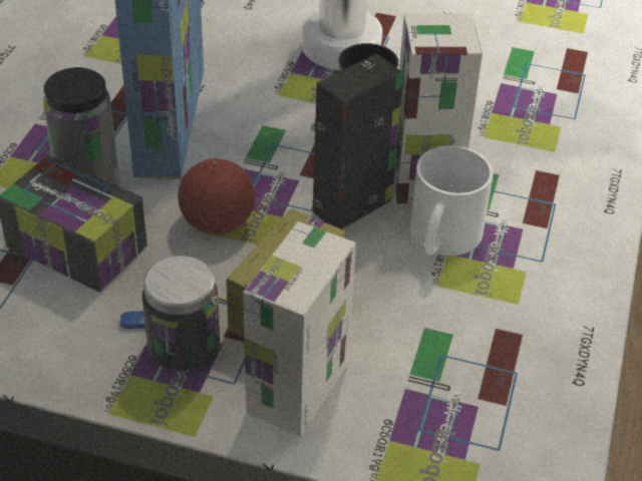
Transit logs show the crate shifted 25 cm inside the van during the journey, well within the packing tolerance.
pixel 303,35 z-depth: 152.8 cm
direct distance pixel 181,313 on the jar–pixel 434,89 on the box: 35.6 cm
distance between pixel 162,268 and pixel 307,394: 18.4 cm
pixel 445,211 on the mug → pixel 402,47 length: 18.2 cm
